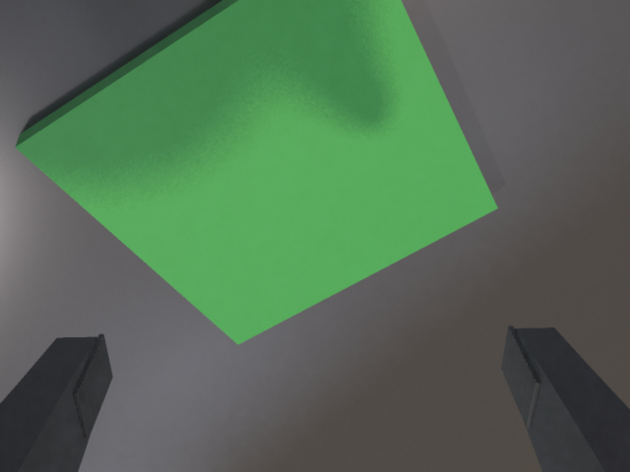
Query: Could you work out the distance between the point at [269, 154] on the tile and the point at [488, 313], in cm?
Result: Roughly 11.5 cm
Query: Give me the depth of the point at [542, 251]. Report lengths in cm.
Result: Roughly 21.5 cm
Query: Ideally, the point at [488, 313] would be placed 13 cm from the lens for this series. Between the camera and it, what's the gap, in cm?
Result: Roughly 23.2 cm
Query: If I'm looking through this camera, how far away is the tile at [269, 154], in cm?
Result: Roughly 16.3 cm
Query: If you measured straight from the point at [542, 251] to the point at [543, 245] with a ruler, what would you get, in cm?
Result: Roughly 0.3 cm
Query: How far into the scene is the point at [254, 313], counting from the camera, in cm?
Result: Roughly 20.1 cm
